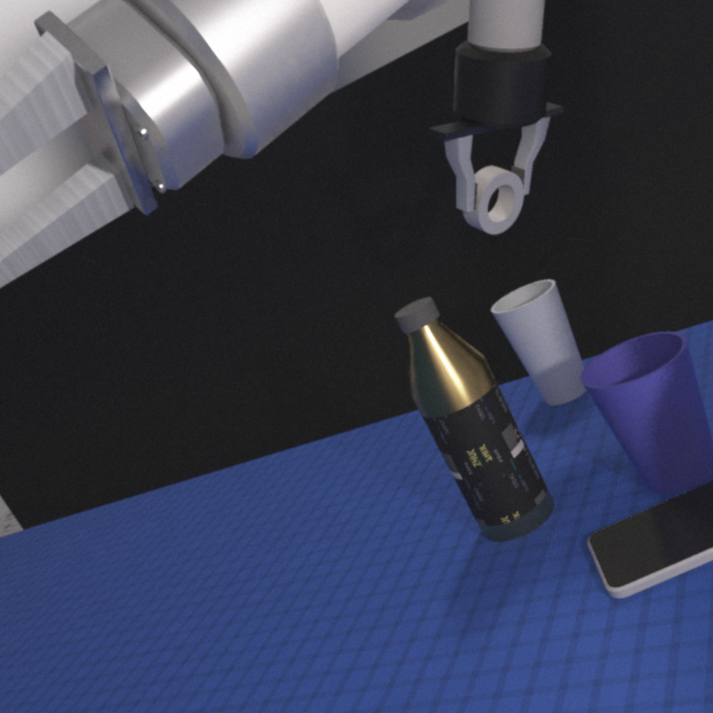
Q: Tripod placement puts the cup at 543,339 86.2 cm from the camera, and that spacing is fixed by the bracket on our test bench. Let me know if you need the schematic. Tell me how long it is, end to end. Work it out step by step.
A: Distance = 86.2 cm (as stated)
Edge pixels: (519, 288), (574, 399)
Apparent size = √((574 − 519)² + (399 − 288)²) = 124 px
Focal length ≈ 890 px
Actual size = distance × apparent size ÷ focal length = 86.2 × 124 ÷ 890 = 12.0 cm
